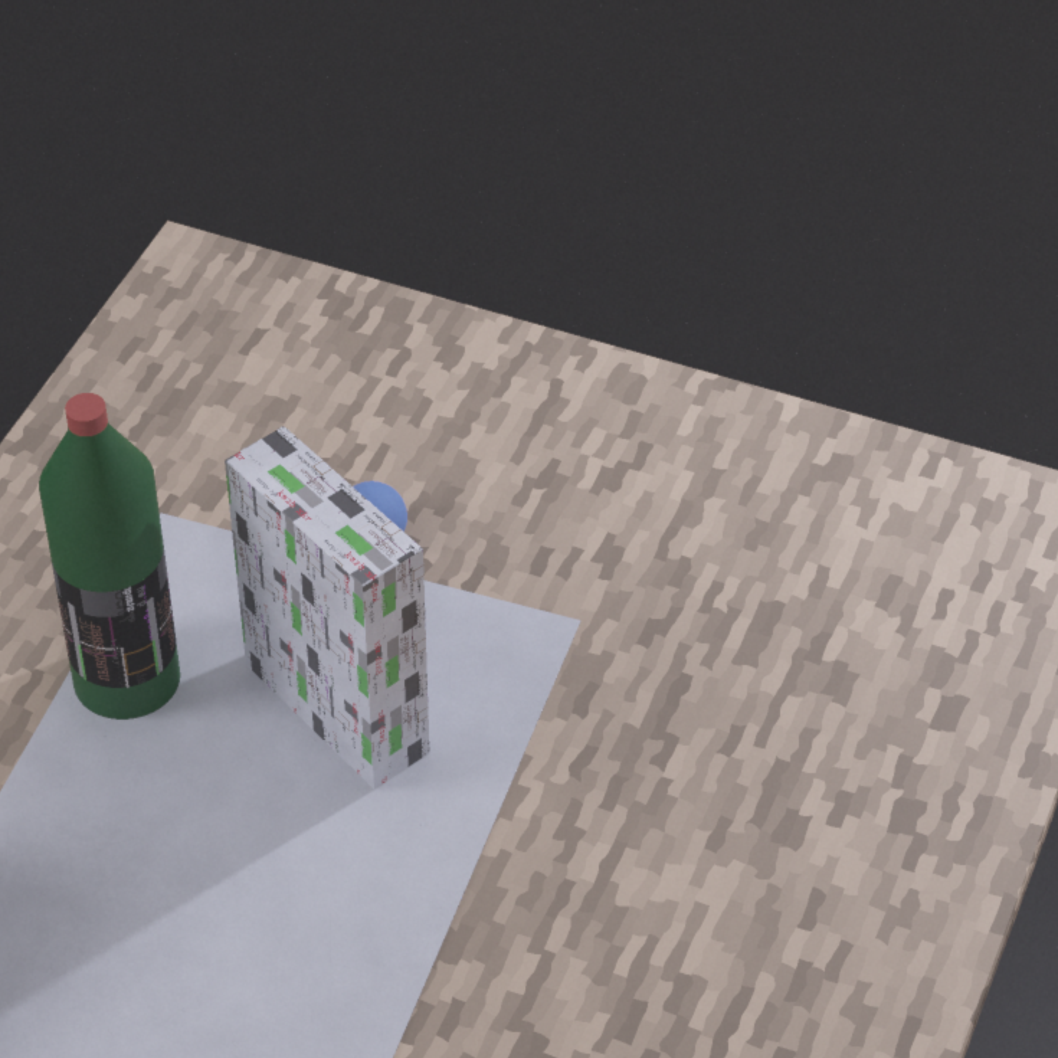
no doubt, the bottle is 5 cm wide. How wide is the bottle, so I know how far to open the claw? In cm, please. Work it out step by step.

Physical size = 5.0 cm (as stated)
No estimate is needed, so the answer is 5.0 cm.
